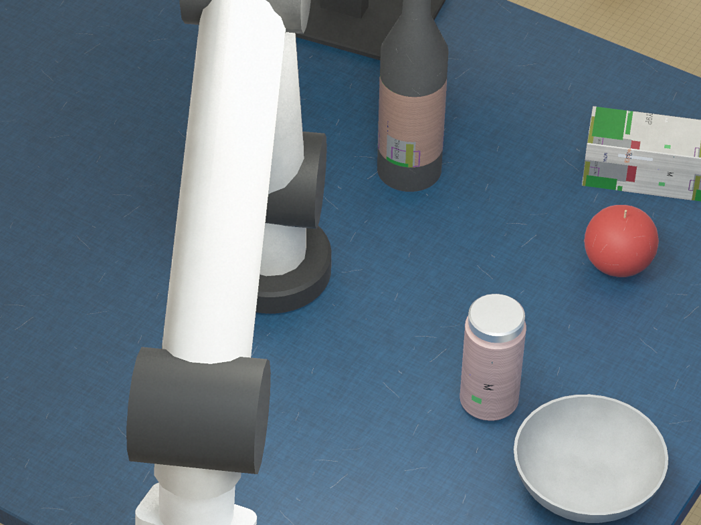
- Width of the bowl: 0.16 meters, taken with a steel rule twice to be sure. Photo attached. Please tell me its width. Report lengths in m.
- 0.16 meters
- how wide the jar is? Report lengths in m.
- About 0.06 meters
